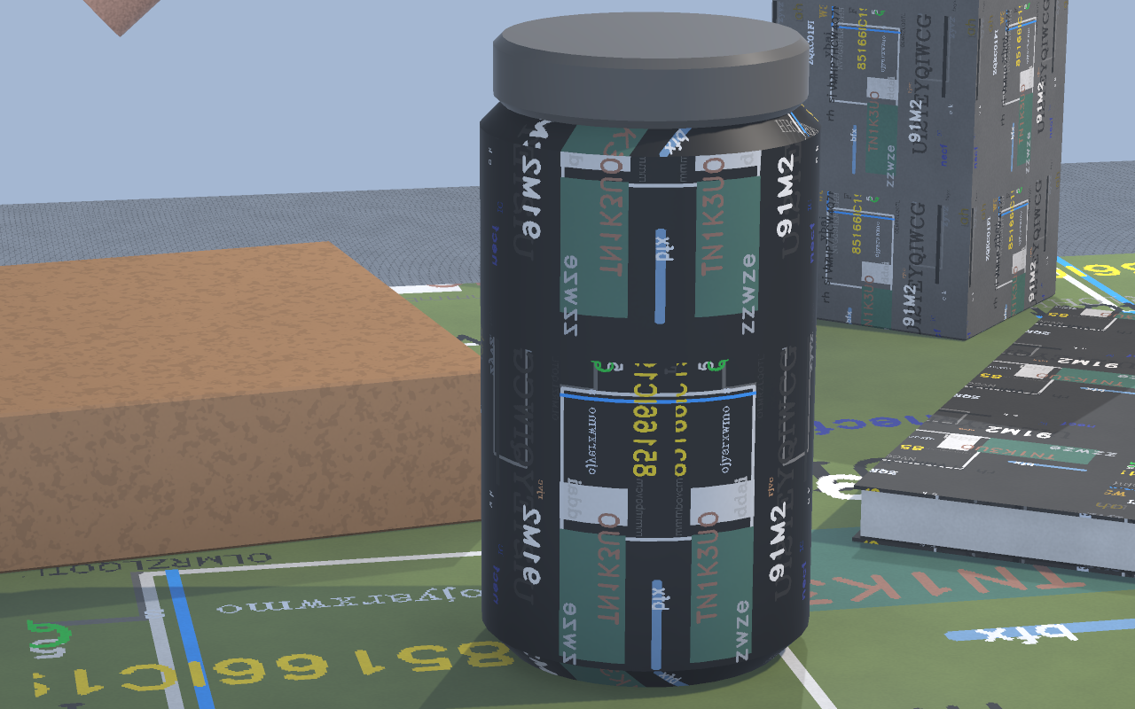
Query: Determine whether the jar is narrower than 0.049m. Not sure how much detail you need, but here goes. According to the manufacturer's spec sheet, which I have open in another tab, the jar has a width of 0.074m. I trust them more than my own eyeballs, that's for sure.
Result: no
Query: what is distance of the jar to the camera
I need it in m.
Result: 0.659m.
